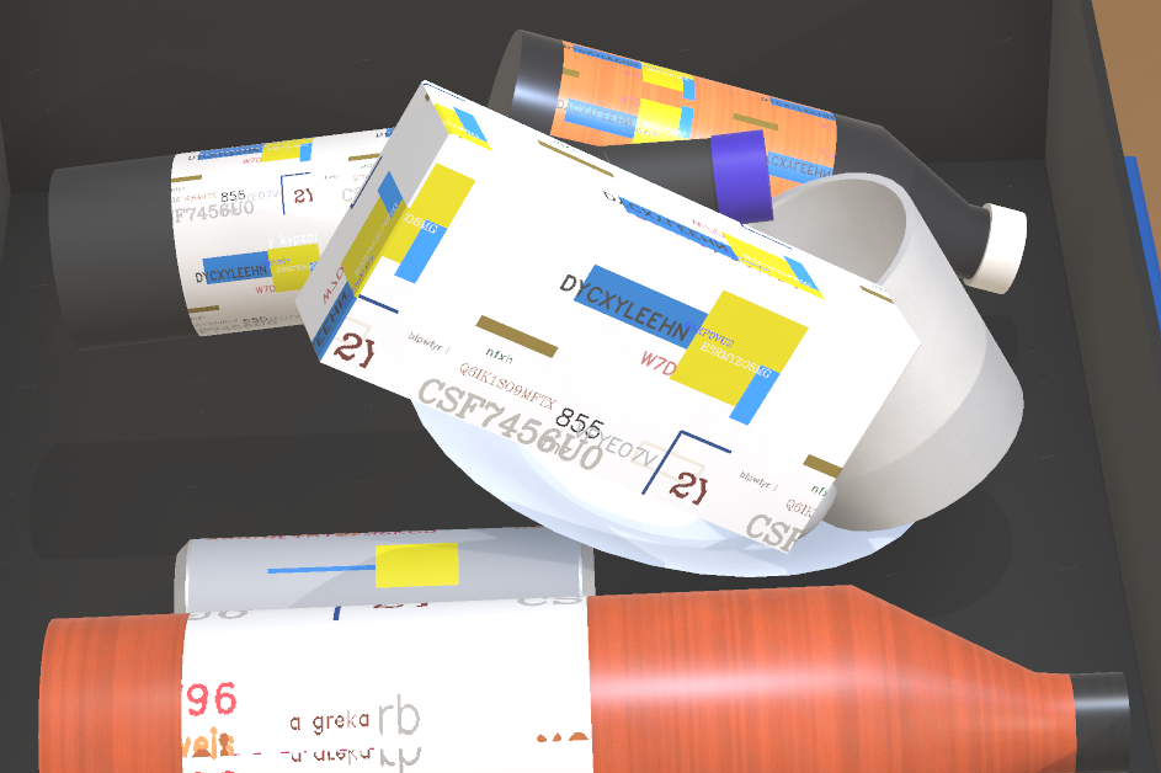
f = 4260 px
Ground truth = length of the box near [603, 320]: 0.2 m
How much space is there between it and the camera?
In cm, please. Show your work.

Physical size = 20.0 cm (given)
Edges: (348, 209), (859, 441)
Size in the image = √((859 − 348)² + (441 − 209)²) = 561 px
Distance = focal length × physical size ÷ size in the image = 4260 × 20.0 ÷ 561 = 151.9 cm
